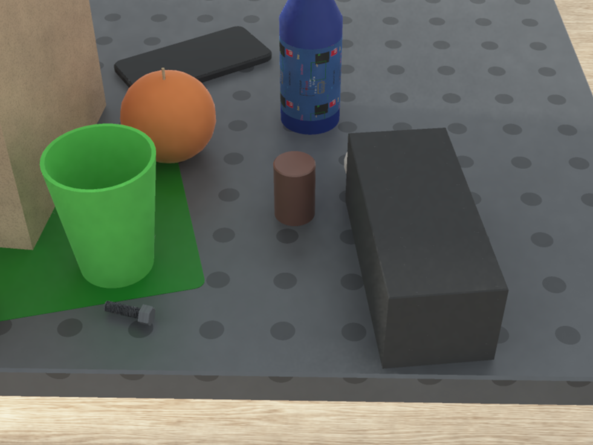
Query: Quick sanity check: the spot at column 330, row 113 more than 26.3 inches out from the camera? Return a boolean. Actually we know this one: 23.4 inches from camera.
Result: False
